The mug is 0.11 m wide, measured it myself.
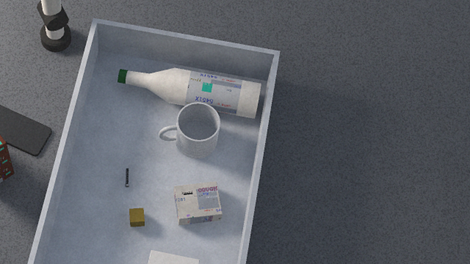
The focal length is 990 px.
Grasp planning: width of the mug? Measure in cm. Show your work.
Real size: about 11.0 cm (given)
Answer: 11.0 cm
